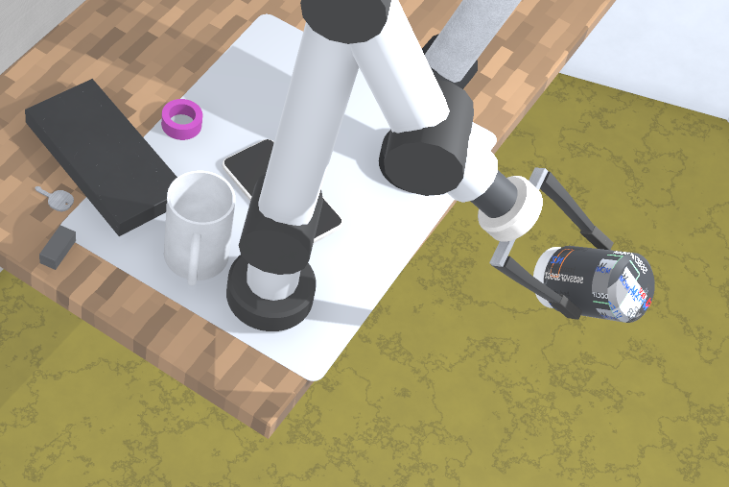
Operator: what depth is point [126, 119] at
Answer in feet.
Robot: 6 ft.
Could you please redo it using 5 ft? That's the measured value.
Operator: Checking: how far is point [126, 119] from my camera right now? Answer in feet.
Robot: 5 ft.
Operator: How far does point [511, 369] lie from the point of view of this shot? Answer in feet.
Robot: 7 ft.
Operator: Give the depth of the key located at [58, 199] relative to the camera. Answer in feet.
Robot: 5 ft.
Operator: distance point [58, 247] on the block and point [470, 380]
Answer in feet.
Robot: 3 ft.
